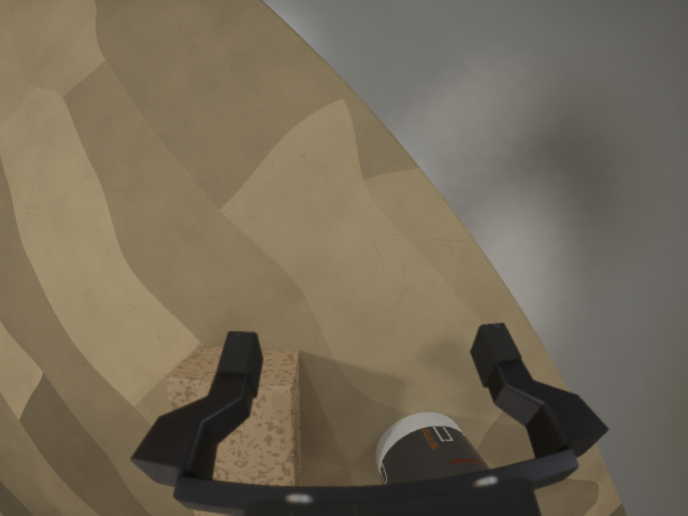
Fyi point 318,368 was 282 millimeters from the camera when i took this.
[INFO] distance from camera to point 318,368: 282 millimeters.
